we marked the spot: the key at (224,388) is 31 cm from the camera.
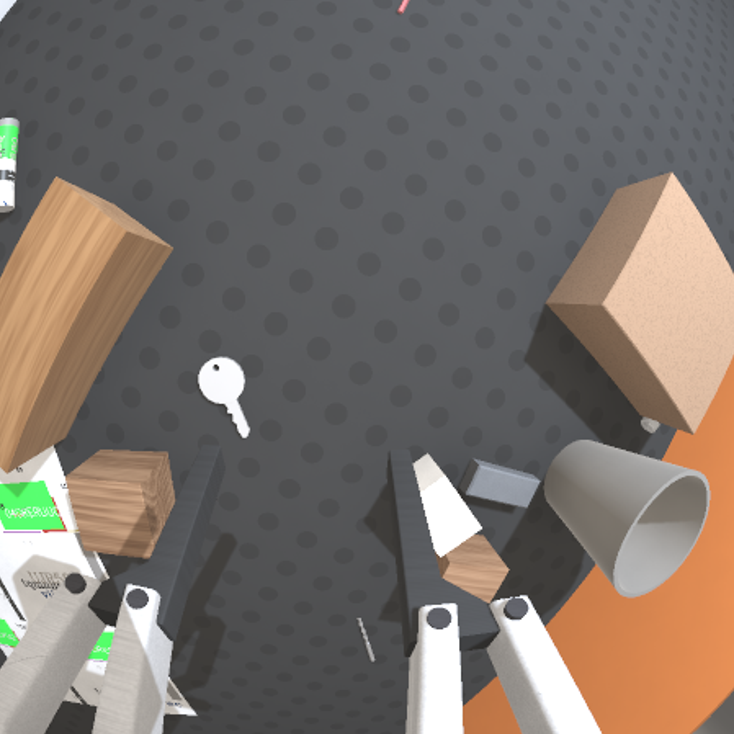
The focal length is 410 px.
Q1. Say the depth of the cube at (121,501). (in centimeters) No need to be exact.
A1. about 25 cm

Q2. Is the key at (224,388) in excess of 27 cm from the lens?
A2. yes

